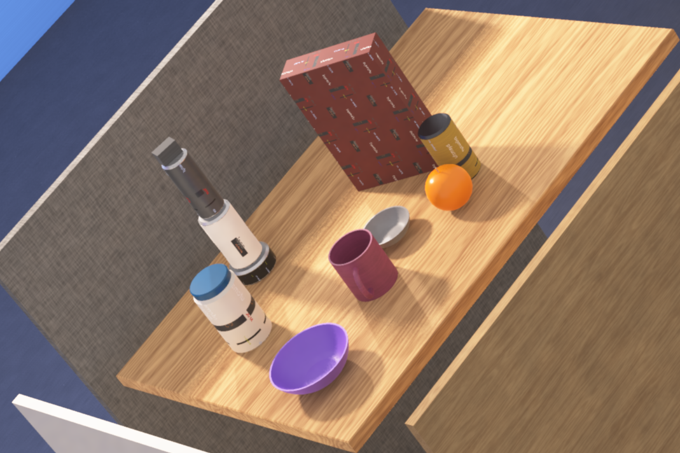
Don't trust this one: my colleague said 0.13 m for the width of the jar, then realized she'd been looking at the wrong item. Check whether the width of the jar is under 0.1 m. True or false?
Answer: true
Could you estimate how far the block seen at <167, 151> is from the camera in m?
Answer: 4.51
